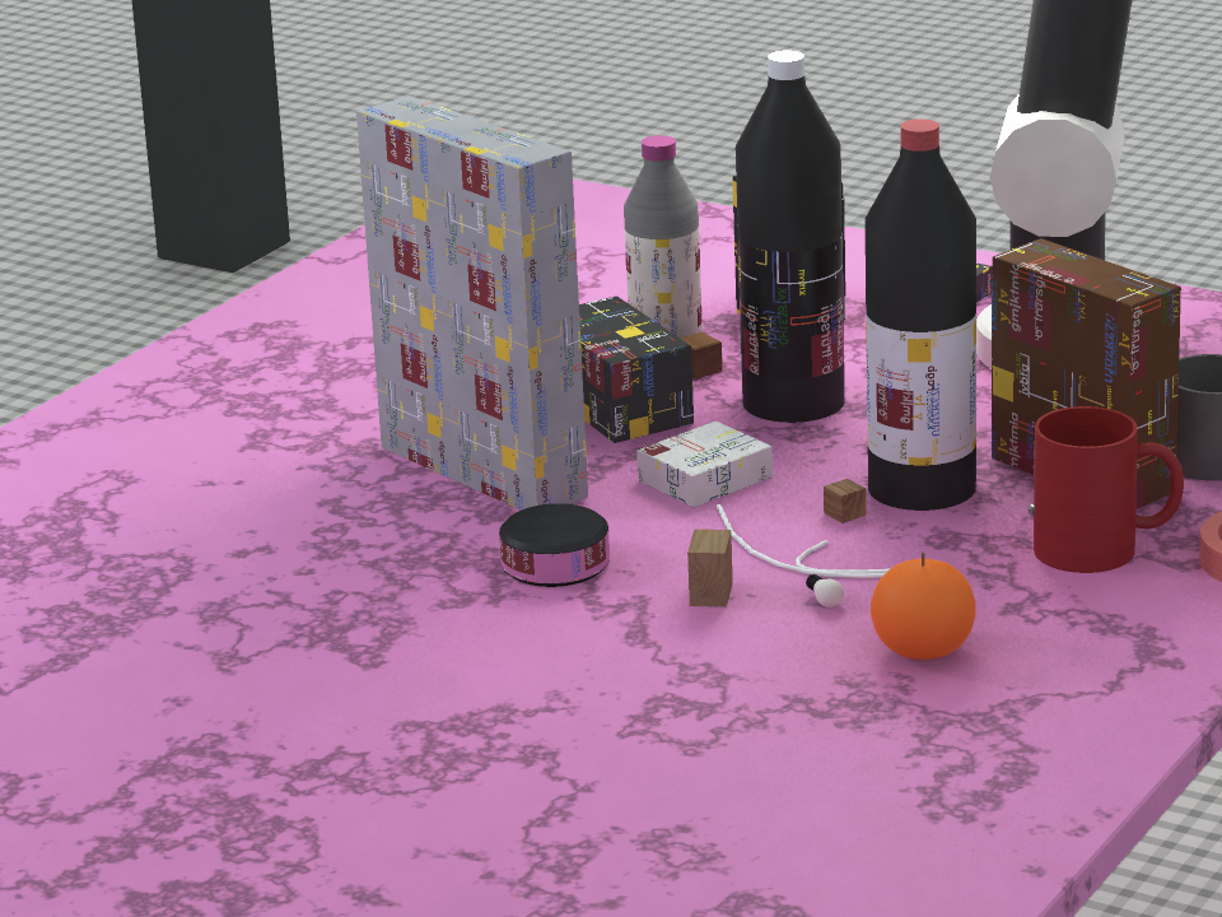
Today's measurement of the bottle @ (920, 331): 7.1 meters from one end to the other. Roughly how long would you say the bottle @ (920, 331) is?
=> About 0.32 meters, going by the photo. Is 7.1 meters a typo?
